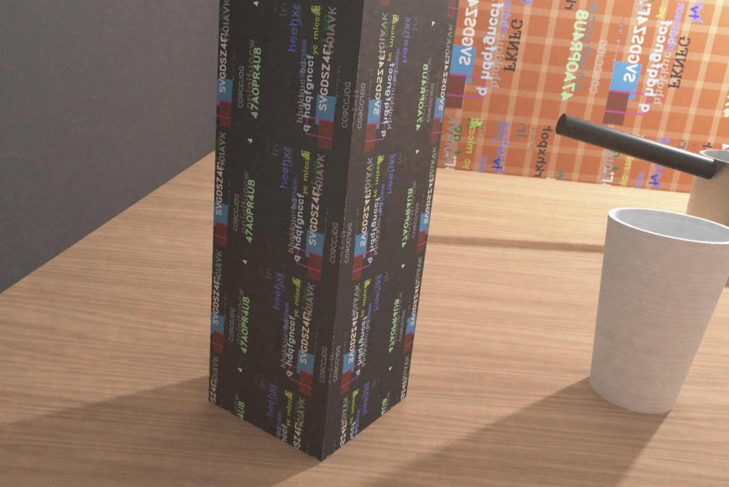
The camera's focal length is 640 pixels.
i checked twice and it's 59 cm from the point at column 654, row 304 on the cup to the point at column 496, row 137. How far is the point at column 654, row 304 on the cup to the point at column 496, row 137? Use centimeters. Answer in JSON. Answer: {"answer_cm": 59}
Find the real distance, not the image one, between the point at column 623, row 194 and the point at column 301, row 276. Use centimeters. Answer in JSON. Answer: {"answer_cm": 68.7}
